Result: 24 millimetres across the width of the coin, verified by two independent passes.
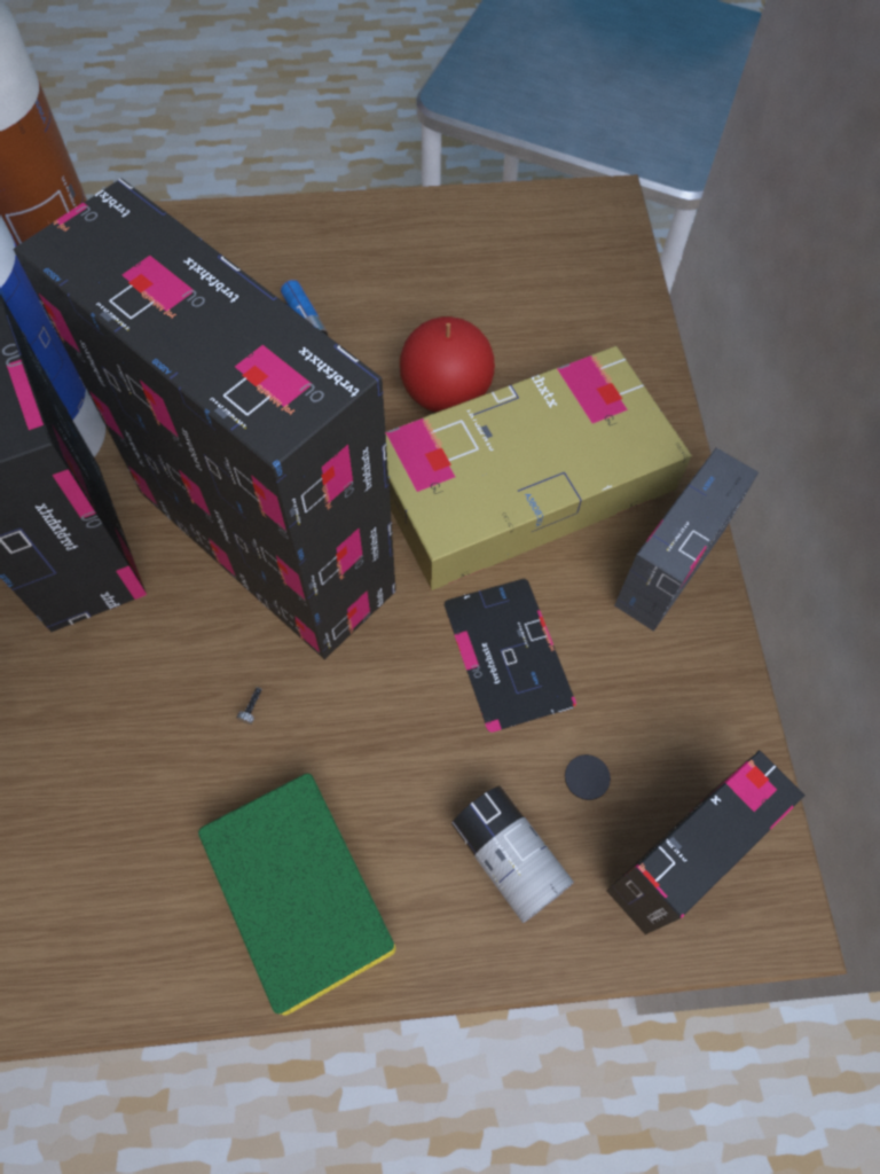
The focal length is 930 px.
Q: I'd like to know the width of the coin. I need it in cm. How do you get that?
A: Physical size ≈ 2.4 cm (given)
Answer: 2.4 cm
